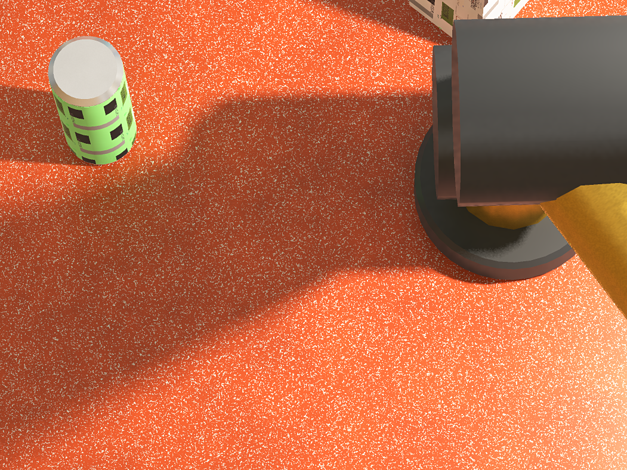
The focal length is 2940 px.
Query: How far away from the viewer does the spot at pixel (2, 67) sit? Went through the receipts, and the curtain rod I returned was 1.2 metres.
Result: 2.21 metres.
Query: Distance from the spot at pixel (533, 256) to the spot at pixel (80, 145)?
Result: 0.34 metres.
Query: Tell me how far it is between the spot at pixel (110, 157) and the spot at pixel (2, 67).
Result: 0.12 metres.
